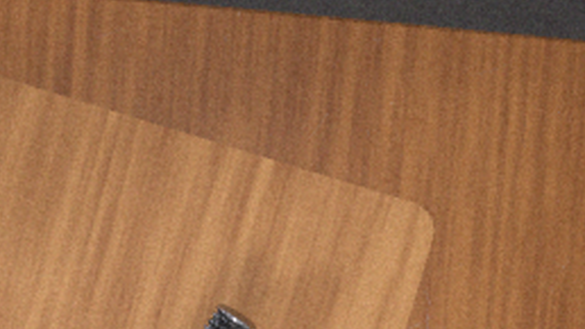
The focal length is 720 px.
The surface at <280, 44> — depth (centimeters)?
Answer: 32.3
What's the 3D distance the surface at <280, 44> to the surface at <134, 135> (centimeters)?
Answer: 7.4
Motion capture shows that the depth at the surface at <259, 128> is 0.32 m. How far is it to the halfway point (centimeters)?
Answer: 16
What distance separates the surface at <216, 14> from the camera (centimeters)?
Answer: 32.3
